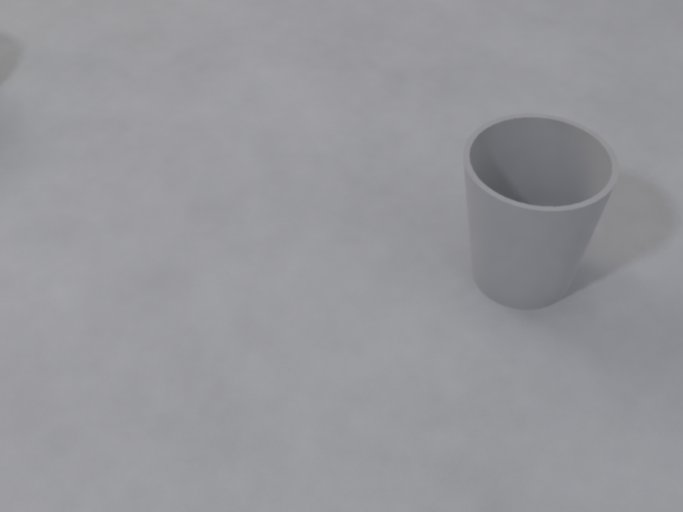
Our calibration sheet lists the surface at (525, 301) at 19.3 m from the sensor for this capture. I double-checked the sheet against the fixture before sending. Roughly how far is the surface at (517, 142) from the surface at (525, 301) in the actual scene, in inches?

Approximately 3.1 inches.

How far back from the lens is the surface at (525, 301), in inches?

It looks closer to 19.3 inches, so I'd double-check that 19.3 m.

